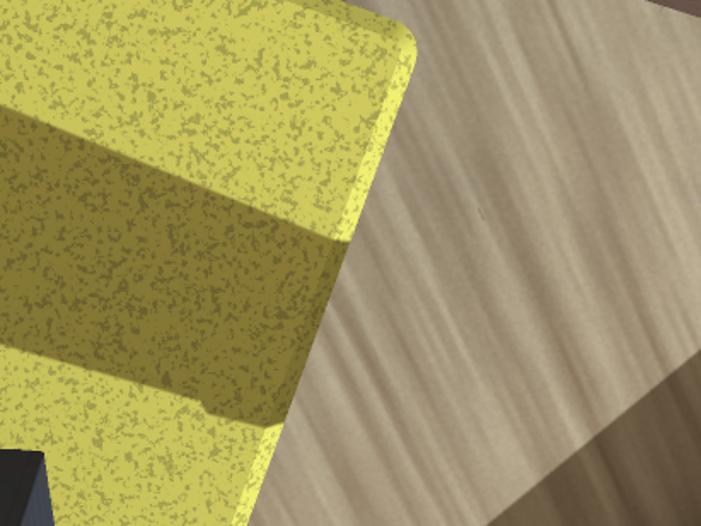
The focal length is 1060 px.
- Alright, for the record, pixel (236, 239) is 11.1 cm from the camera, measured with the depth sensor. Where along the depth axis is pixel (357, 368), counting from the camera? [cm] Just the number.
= 14.7
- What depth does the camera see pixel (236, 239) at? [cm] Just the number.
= 11.1
